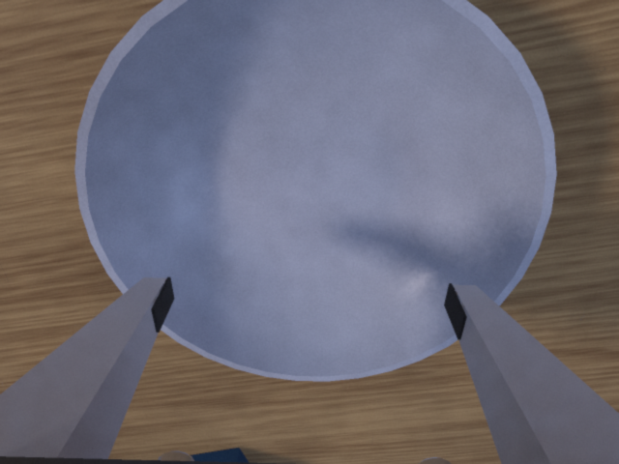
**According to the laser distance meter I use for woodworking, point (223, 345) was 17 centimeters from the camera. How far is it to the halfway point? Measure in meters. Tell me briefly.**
Going by the figure you gave, it's 0.085m.

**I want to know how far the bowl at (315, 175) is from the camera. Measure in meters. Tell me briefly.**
Along the camera's viewing axis, the bowl at (315, 175) is 0.159m out.

